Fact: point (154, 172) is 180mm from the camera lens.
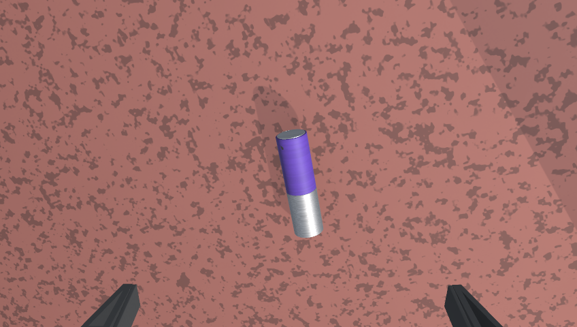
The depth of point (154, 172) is 180mm.
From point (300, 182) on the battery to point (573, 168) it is 94mm.
